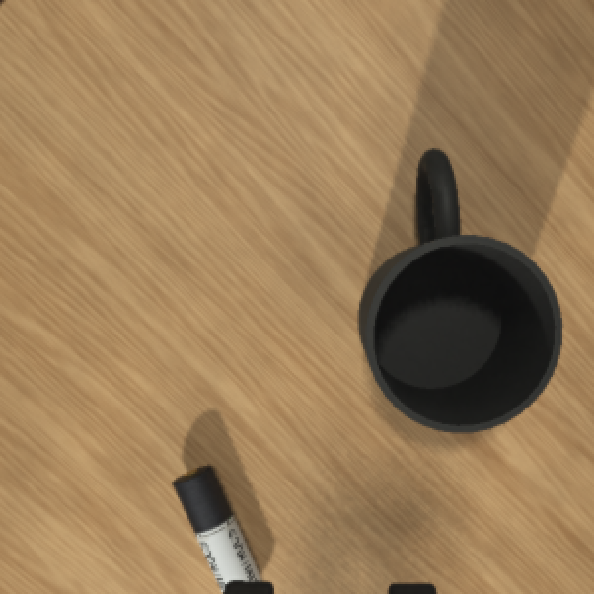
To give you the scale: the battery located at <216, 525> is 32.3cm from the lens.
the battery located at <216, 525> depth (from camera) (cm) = 32.3
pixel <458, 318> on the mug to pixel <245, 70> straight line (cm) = 15.3
